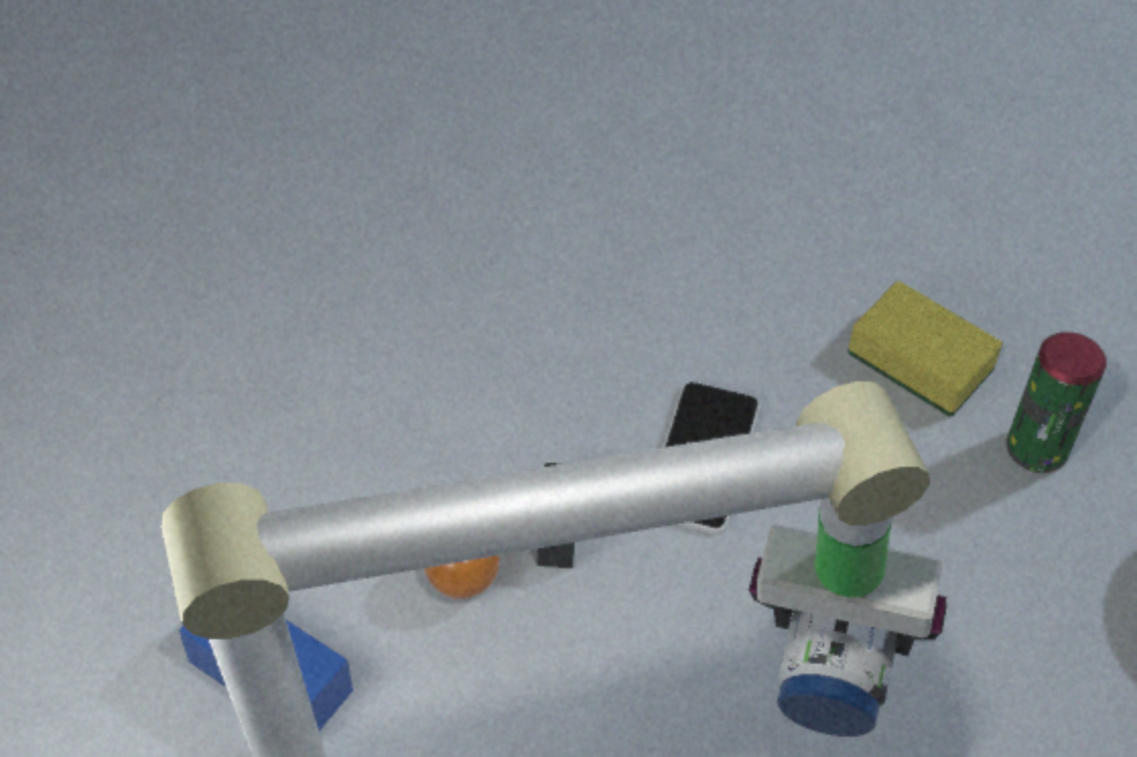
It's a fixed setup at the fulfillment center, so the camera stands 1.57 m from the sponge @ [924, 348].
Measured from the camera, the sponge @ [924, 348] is 1.57 m away.
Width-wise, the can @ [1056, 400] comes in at 0.05 m.
